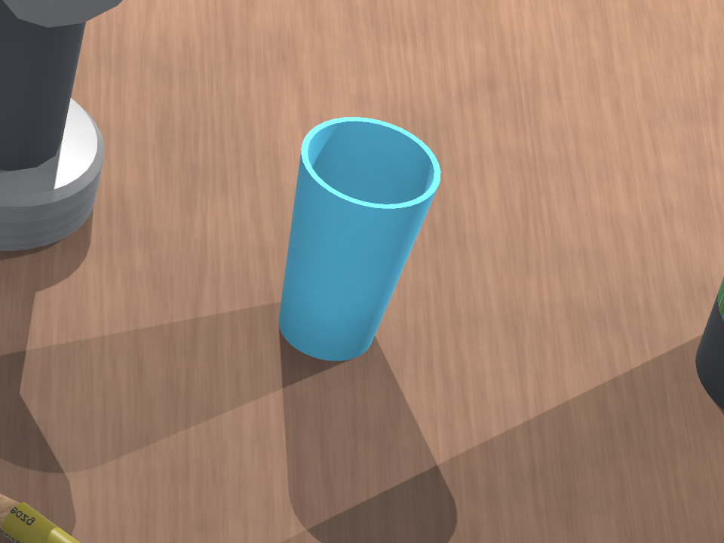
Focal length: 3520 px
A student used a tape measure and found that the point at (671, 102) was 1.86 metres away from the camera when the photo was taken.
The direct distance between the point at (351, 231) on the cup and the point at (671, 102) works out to 0.33 metres.
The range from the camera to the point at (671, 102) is 1.86 metres.
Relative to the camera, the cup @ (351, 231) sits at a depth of 1.59 metres.
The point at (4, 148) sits 1.64 metres from the camera.
